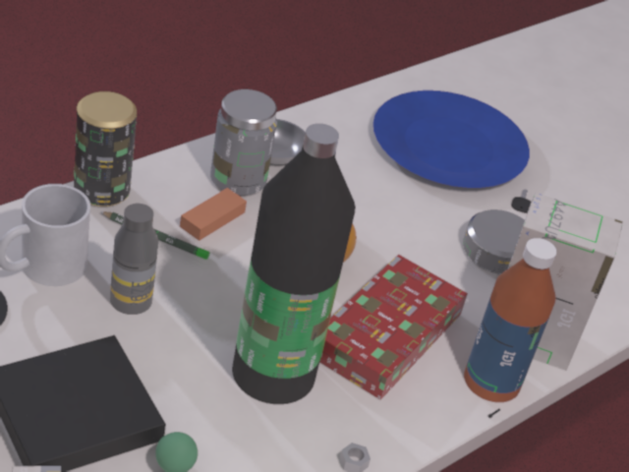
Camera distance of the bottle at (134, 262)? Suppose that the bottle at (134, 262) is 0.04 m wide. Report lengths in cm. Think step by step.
Actual span = 4.0 cm (as stated)
Edge pixels: (113, 257), (156, 260)
Span in pixels = sqrt((156 - 113)**2 + (260 - 257)**2) = 43 px
Focal length ~ 1250 px
Distance from the camera = focal length * actual span / span in pixels = 1250 * 4.0 / 43 = 116.3 cm
